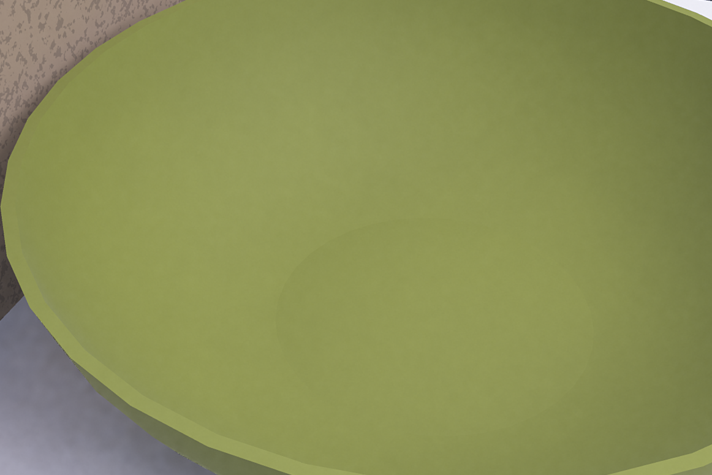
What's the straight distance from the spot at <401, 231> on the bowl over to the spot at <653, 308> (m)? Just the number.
0.07
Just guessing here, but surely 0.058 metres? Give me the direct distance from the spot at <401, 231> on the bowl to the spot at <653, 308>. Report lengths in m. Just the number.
0.07
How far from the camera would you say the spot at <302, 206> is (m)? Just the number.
0.323
